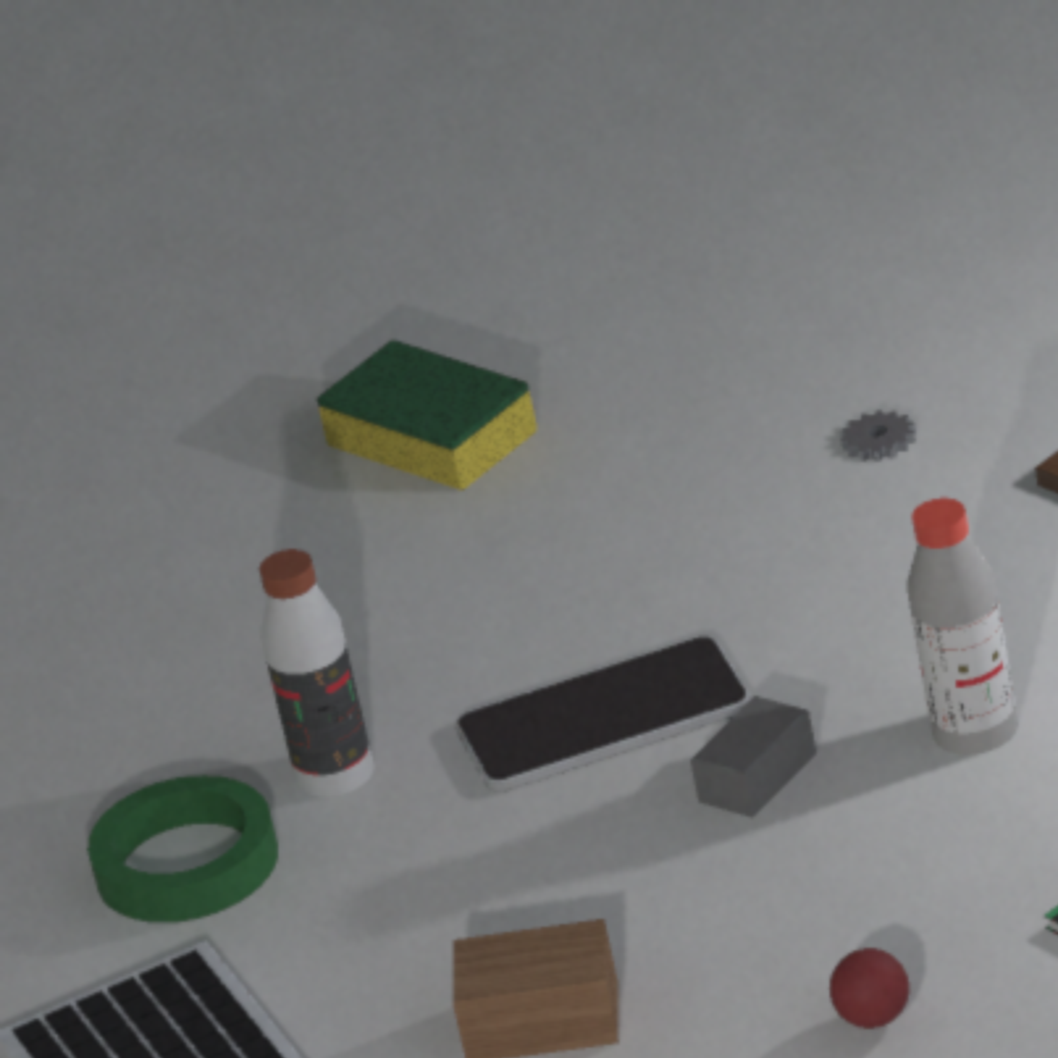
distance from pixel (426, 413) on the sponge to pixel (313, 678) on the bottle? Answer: Around 0.33 meters.
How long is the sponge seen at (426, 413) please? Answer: Around 0.12 meters.
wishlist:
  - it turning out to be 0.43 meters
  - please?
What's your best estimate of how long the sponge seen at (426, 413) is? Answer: Around 0.12 meters.
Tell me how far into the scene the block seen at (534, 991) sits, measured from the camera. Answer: Around 3.7 meters.
